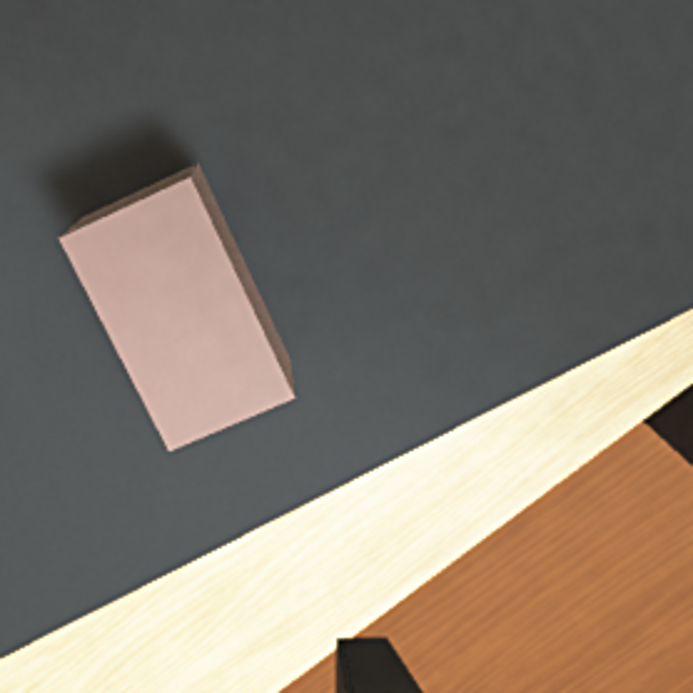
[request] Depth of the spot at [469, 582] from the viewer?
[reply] Estimated at 111.3 cm.
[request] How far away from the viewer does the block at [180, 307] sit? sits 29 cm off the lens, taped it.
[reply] No need to estimate: it's 29 cm.
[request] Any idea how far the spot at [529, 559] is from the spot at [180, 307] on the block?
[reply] I get 90.1 cm.
